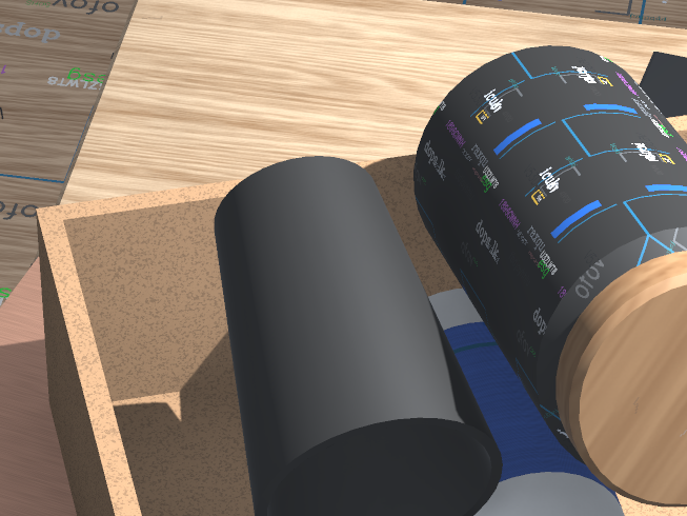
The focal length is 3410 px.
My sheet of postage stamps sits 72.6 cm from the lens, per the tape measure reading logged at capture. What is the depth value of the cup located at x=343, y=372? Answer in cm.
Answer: The cup located at x=343, y=372 has a depth from the camera of 86.8 cm.
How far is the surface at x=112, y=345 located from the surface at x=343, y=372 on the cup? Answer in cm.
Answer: A straight line from the surface at x=343, y=372 on the cup to the surface at x=112, y=345 would be 14.5 cm long.
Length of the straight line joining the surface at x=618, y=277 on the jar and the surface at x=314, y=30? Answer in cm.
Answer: The straight-line distance between the surface at x=618, y=277 on the jar and the surface at x=314, y=30 is 33.3 cm.
